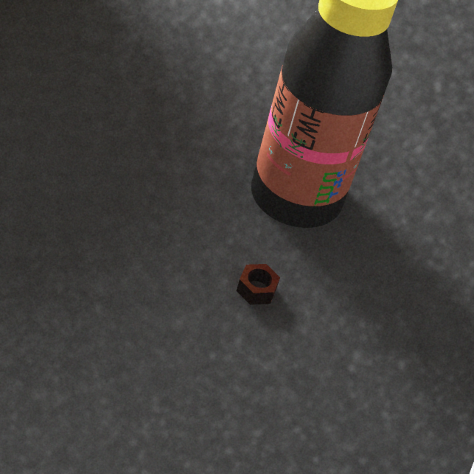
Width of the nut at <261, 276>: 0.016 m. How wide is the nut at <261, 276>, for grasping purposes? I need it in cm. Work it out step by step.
Actual size = 1.6 cm (as stated)
No estimate is needed, so the answer is 1.6 cm.
